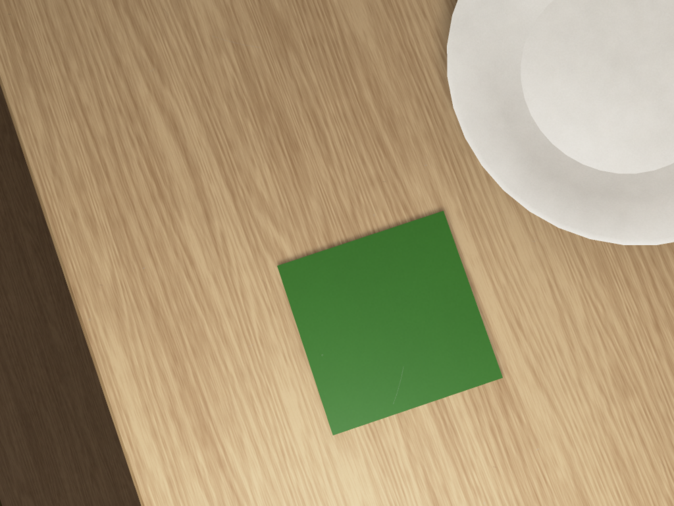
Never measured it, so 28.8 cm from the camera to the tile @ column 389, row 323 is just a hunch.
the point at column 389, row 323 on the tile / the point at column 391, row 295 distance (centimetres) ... 1.5
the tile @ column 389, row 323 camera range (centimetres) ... 57.6
